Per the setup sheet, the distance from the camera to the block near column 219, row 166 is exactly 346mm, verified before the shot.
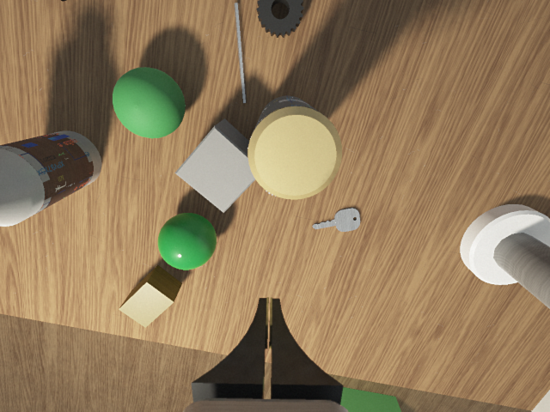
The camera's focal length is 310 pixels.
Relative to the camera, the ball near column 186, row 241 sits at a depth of 383mm.
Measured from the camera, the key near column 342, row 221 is 447mm away.
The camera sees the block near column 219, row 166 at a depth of 346mm.
